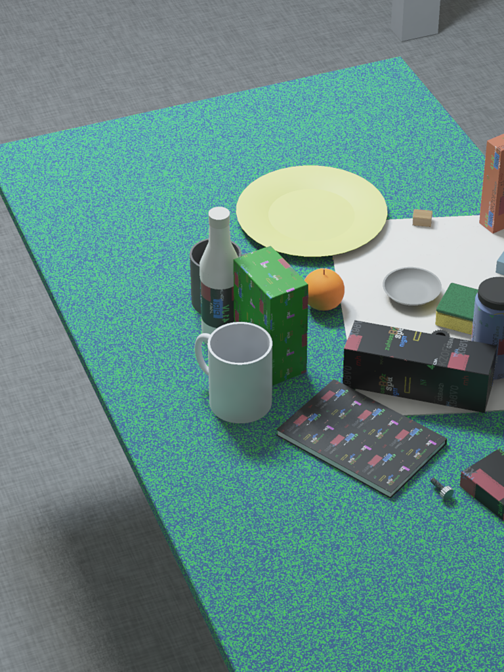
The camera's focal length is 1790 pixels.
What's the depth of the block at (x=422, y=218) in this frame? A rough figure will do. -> 2.9 m.
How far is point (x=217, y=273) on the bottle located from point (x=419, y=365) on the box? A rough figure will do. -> 0.3 m.
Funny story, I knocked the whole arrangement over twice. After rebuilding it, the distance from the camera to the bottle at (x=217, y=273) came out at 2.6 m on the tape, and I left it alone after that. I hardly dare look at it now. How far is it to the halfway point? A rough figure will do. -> 1.3 m.
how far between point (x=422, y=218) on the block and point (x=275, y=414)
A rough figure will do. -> 0.5 m.
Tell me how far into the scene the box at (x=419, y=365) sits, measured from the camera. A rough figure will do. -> 2.6 m.
